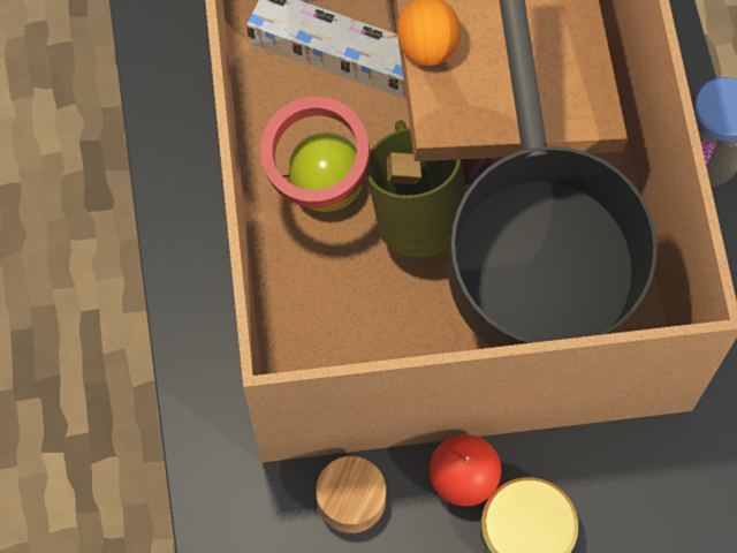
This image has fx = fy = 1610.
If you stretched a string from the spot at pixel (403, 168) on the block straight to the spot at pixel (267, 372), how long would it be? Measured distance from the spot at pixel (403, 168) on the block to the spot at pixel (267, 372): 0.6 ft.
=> I'll go with the given 0.6 ft.
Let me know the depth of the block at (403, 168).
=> The depth is 3.9 ft.
